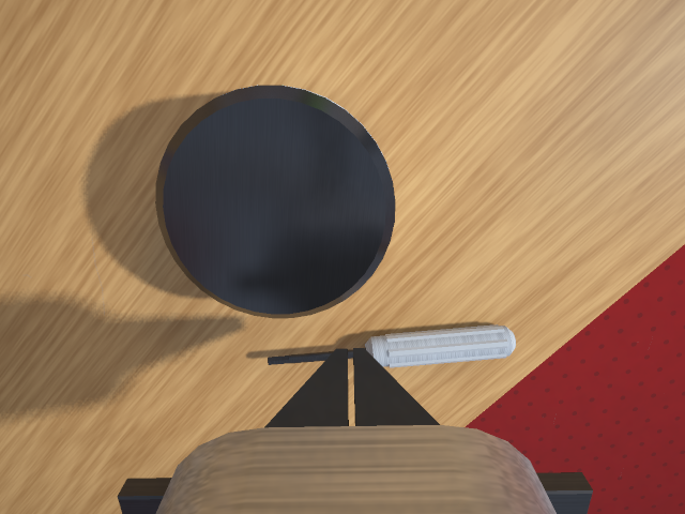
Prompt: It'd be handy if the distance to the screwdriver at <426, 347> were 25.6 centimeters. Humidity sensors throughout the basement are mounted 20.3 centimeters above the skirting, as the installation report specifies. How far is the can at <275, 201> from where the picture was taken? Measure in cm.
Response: That's 14.7 centimeters.

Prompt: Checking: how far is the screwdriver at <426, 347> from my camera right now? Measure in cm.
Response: Around 19.3 centimeters.

